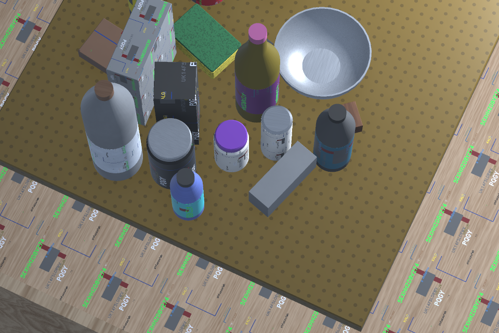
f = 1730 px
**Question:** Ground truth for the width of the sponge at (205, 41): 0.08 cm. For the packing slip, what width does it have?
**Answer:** That 0.08 cm doesn't fit this picture. I'd estimate 0.08 metres.

